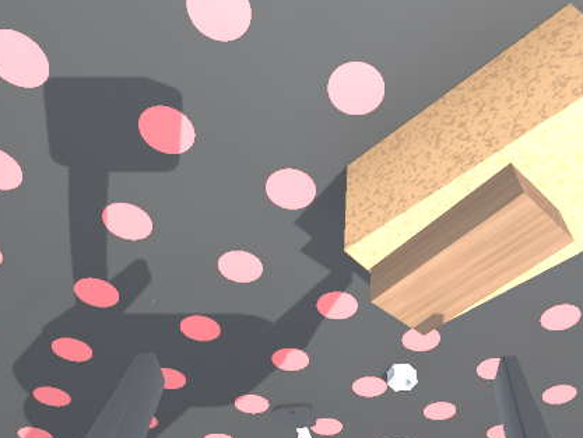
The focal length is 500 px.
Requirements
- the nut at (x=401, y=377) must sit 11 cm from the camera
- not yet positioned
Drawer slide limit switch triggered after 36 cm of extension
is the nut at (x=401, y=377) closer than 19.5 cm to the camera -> no
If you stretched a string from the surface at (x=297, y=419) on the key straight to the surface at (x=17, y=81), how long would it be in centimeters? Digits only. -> 25.9
